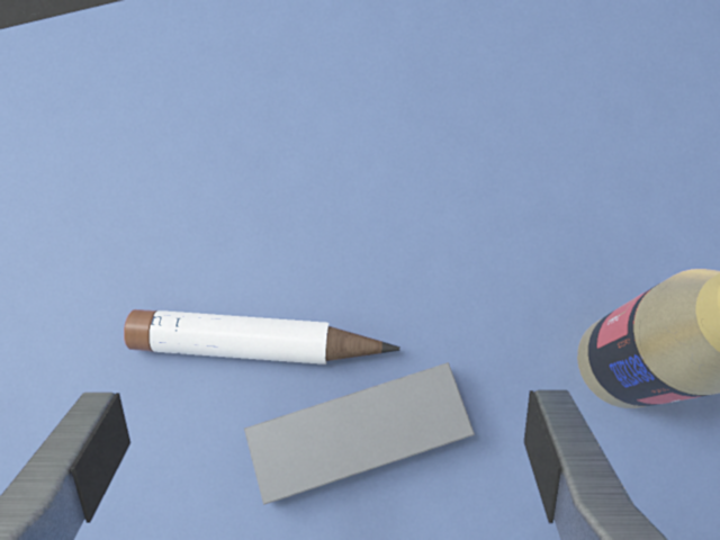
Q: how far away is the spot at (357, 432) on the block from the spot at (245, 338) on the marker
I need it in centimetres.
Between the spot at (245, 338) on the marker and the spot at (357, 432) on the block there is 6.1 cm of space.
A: 6.1 cm
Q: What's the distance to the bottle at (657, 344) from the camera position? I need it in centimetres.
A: approx. 20.6 cm
